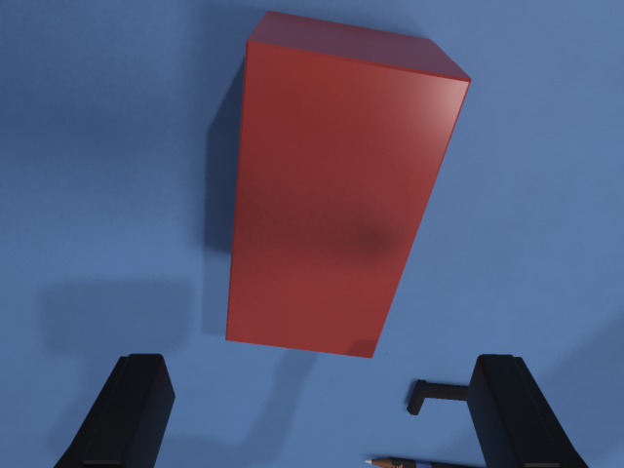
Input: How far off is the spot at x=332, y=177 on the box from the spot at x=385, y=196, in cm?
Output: 1.8 centimetres
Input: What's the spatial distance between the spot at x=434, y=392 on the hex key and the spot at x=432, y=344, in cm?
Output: 3.6 centimetres
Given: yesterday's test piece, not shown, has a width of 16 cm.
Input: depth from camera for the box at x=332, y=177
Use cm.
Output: 13.9 centimetres
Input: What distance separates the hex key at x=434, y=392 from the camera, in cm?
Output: 27.7 centimetres
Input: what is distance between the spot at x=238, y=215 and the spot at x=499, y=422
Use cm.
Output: 9.6 centimetres
